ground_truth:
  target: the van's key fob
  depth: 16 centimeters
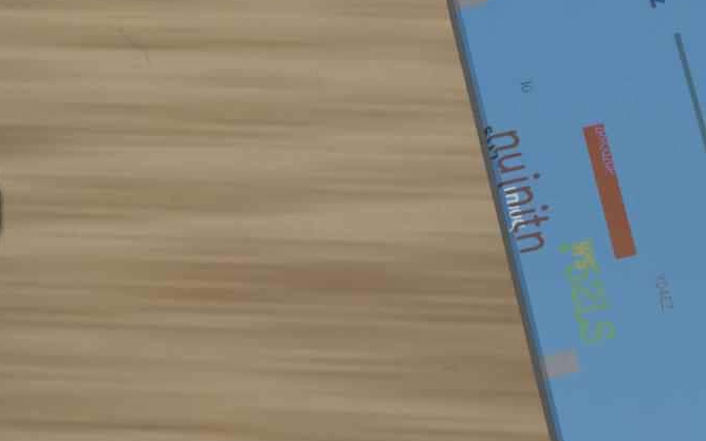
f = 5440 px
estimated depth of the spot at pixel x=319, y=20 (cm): 102
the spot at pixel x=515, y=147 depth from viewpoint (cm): 90
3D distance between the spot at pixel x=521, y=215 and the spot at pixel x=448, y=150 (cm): 11
